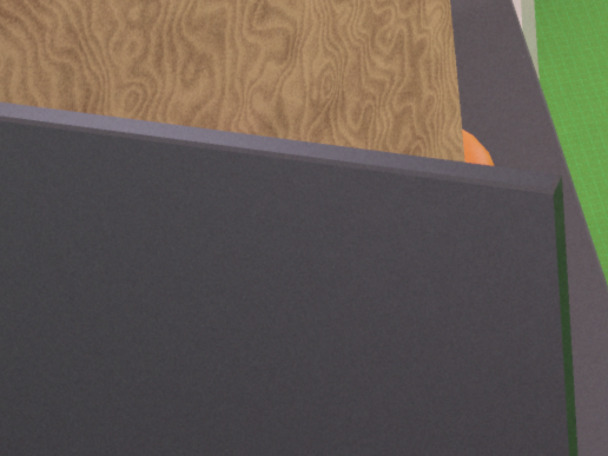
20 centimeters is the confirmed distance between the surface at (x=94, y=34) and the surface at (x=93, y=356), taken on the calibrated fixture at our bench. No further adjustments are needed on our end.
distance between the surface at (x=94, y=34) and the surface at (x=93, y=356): 20 centimeters
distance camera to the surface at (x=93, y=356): 59.2 centimeters
